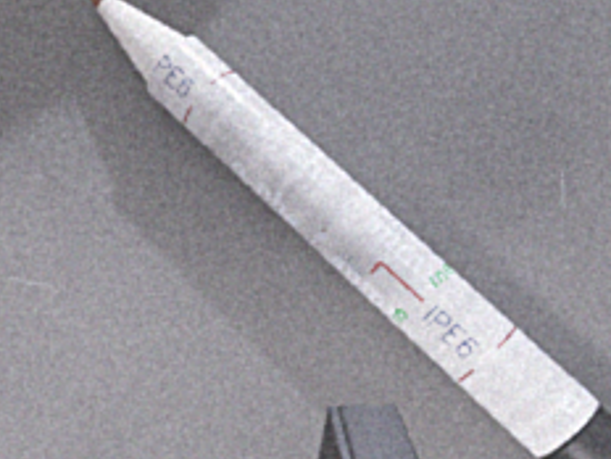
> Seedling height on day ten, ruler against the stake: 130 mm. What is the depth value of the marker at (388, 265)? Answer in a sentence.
Seen from the camera, the marker at (388, 265) lies at a depth of 155 mm.
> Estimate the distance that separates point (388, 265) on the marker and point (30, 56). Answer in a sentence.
In the real scene, point (388, 265) on the marker and point (30, 56) are separated by 81 mm, point to point.
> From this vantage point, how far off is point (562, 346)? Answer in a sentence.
The camera is separated from point (562, 346) by 166 mm.
